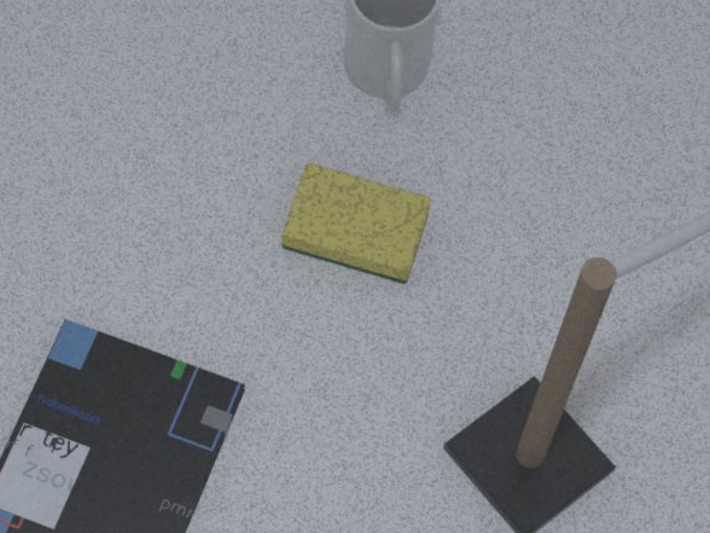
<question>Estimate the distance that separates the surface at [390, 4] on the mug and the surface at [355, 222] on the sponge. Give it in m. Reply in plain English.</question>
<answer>The distance is about 0.2 meters.</answer>
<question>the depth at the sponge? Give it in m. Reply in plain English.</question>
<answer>That's 1.58 meters.</answer>
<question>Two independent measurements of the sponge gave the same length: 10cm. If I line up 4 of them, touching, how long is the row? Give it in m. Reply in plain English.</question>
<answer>Going by the figure you gave, it's 0.4 meters.</answer>
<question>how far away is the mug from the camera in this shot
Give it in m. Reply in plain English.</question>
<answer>The camera is 1.59 meters from the mug.</answer>
